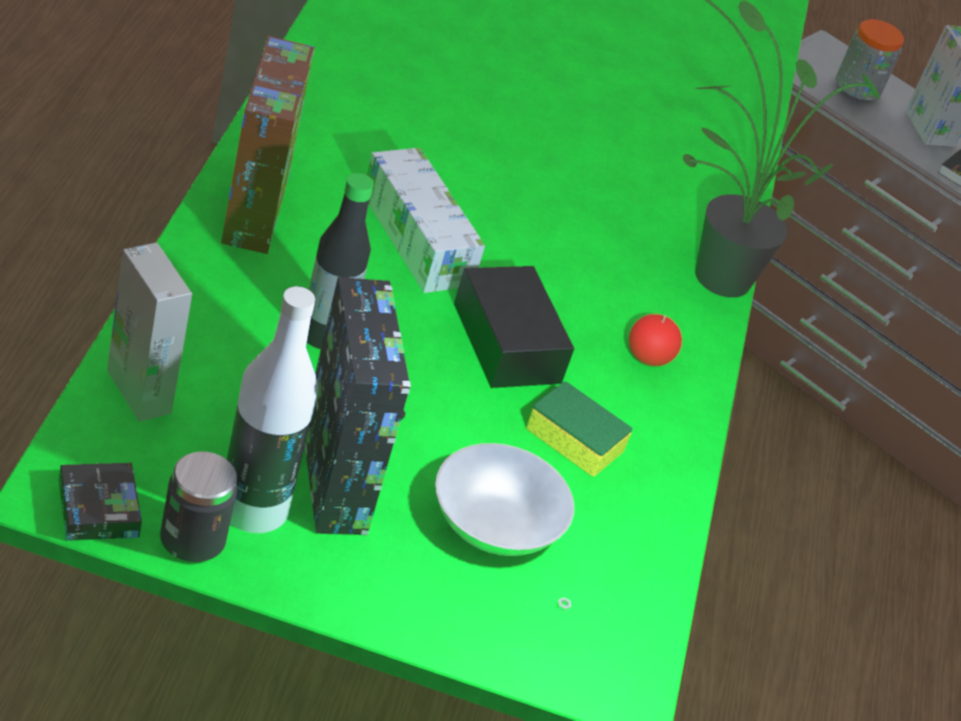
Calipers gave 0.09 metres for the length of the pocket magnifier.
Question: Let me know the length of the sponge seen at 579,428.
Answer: 0.11 metres

